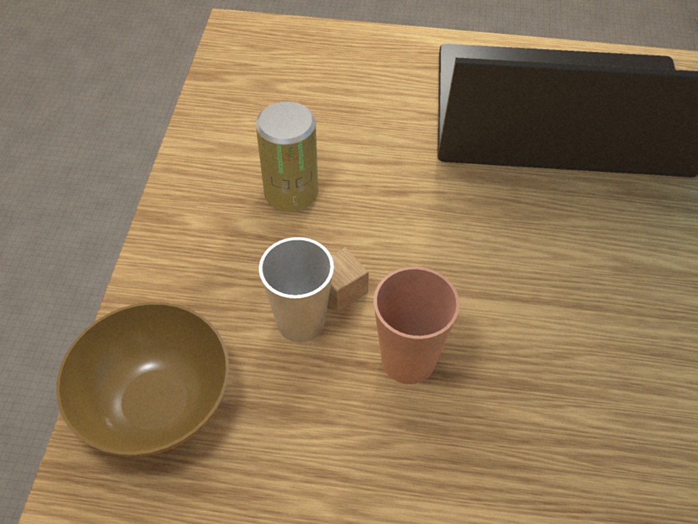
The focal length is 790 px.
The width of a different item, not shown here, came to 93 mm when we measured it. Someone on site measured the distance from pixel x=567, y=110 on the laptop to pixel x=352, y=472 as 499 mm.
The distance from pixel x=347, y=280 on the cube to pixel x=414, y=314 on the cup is 90 mm.
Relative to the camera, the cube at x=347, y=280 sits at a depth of 928 mm.
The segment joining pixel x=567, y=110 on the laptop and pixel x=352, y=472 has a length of 499 mm.
